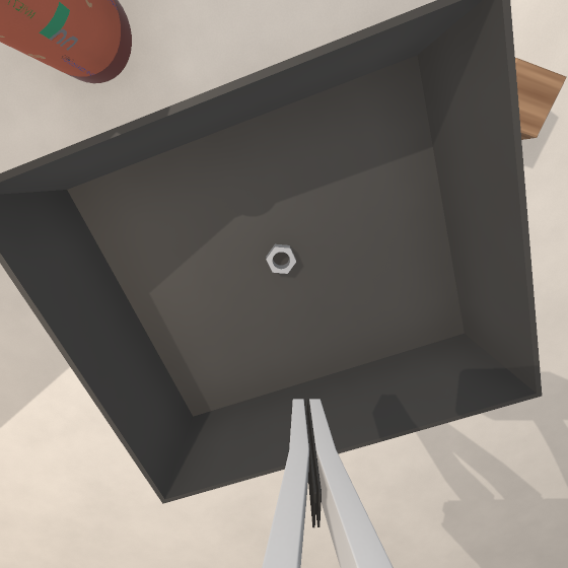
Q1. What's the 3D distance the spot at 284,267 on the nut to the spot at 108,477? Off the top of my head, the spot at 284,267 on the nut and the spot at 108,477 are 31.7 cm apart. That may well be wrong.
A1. 27.8 cm.

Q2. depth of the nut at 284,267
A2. 23.2 cm.

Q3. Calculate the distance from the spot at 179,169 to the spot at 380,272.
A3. 16.6 cm.

